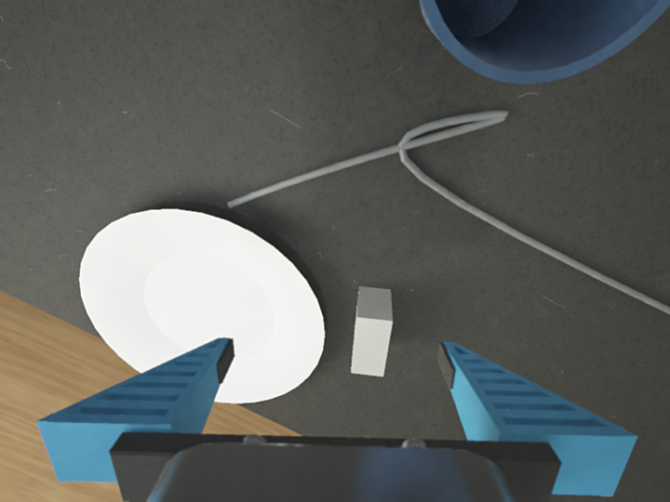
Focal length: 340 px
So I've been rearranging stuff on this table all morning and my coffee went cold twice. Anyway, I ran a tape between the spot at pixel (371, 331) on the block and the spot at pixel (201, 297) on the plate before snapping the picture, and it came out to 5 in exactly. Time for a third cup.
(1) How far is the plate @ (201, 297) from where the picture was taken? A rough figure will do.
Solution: approximately 10 in
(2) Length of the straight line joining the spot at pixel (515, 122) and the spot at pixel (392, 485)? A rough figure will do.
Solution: approximately 7 in
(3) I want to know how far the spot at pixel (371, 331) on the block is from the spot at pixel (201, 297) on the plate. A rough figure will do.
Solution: 5 in
